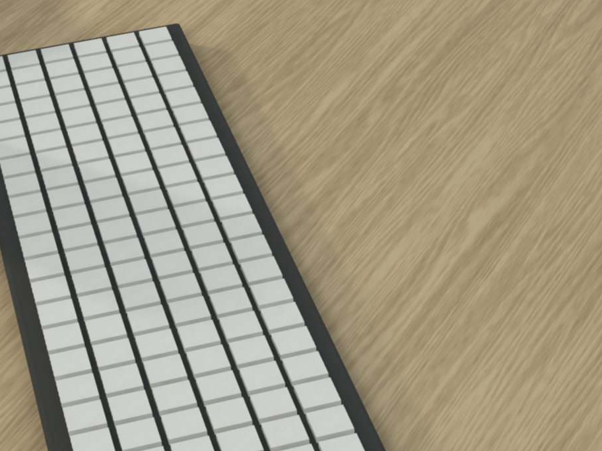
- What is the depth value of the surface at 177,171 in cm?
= 87.9
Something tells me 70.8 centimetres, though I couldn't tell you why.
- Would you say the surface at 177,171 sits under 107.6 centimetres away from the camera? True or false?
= true
